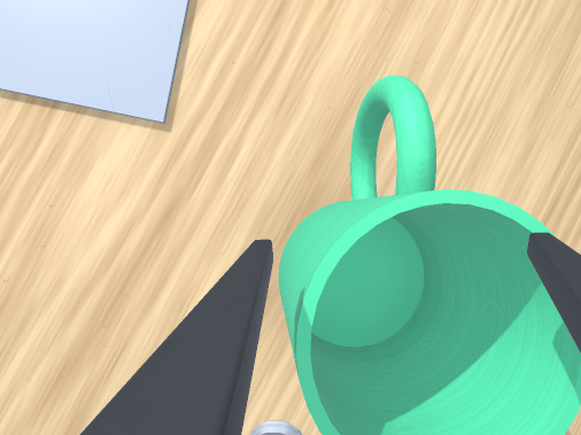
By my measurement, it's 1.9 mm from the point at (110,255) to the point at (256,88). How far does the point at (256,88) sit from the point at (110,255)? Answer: Roughly 94 mm. The 1.9 mm figure must have the wrong number or unit.
